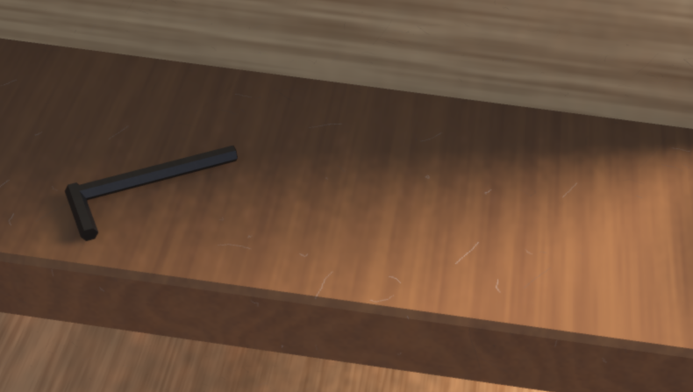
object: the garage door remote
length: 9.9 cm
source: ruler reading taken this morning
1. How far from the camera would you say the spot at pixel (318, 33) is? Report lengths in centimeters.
Approx. 39.7 cm
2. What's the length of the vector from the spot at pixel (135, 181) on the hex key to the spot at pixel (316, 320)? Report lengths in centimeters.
Approx. 7.7 cm
